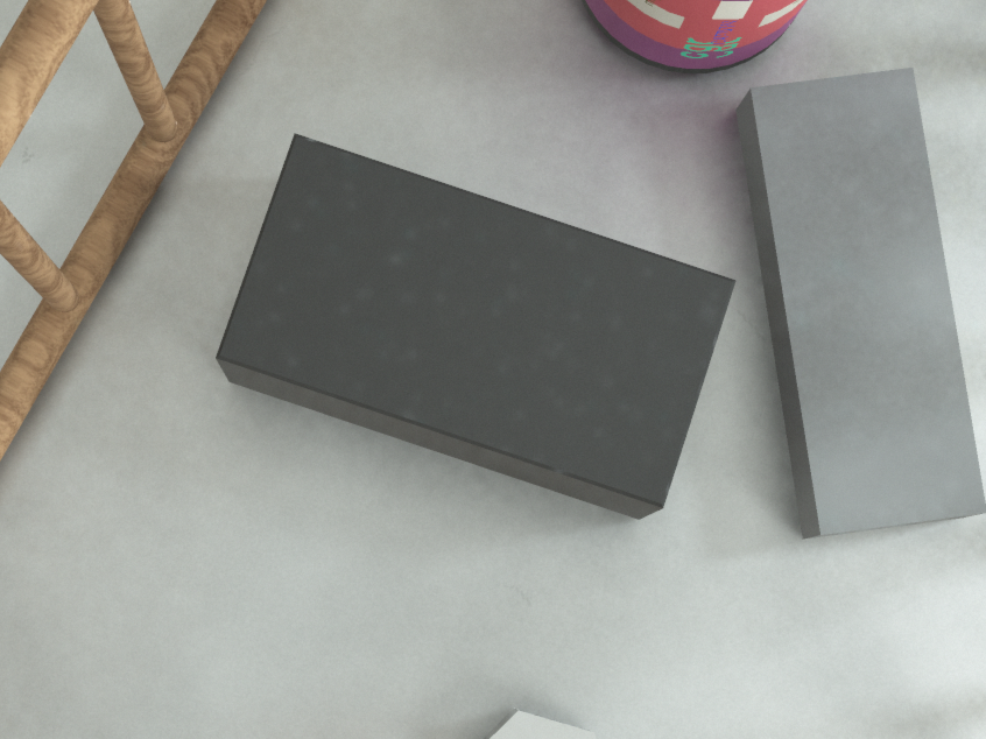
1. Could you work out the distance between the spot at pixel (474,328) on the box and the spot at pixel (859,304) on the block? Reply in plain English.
Looks like 9.7 cm.
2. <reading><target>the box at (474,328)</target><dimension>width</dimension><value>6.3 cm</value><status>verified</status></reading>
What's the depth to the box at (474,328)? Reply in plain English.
It's 47.7 cm away.
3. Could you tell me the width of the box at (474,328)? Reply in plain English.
6.3 cm, going by the figure you gave.
